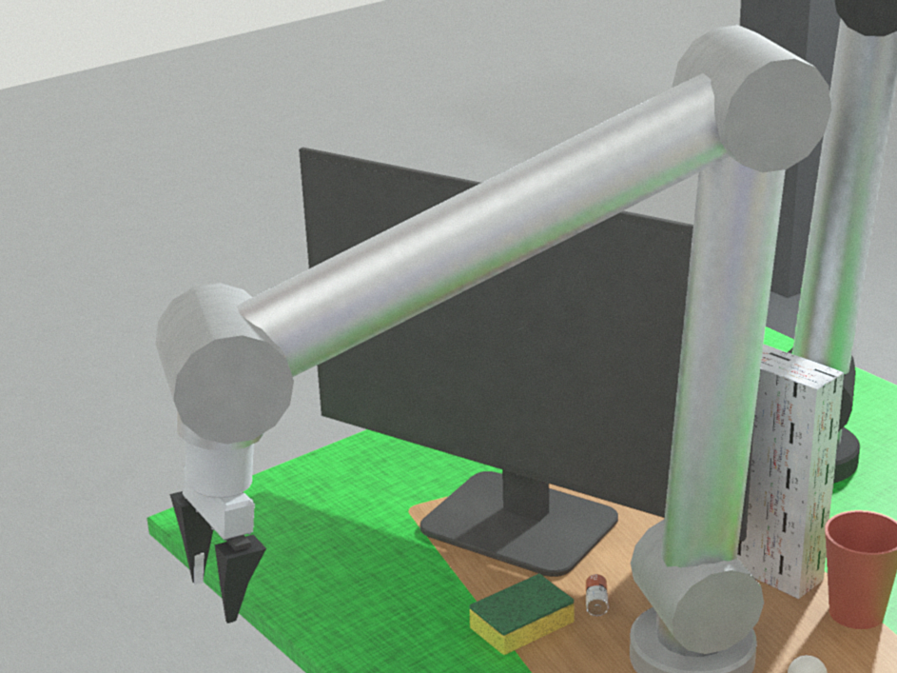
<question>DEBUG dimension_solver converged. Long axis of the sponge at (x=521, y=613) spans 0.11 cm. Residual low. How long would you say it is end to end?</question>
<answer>That 0.11 cm doesn't fit this picture. I'd estimate 0.11 metres.</answer>
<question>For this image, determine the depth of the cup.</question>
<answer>1.81 metres.</answer>
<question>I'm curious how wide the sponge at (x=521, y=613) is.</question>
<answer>I'd put it at 0.07 metres.</answer>
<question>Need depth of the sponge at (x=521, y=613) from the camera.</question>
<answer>Around 1.85 metres.</answer>
